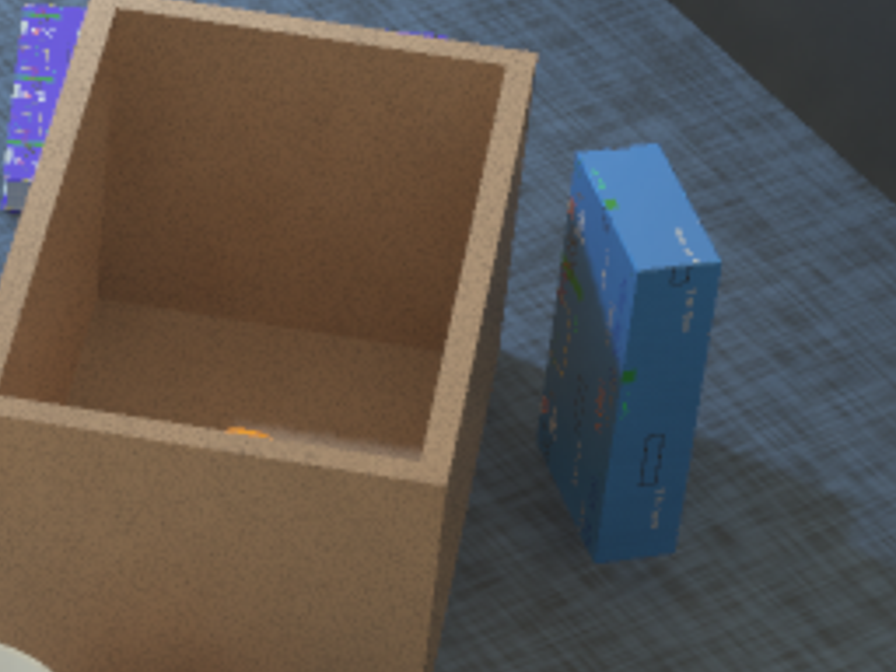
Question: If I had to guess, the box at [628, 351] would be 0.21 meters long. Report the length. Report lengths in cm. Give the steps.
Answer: Depth ≈ 237.2 cm
Edges: (600, 562), (657, 146)
Size in the image = √((657 - 600)² + (562 - 146)²) = 420 px
Focal length ≈ 5420 px
Physical size = depth × size in the image / focal length = 237.2 × 420 / 5420 = 18.4 cm
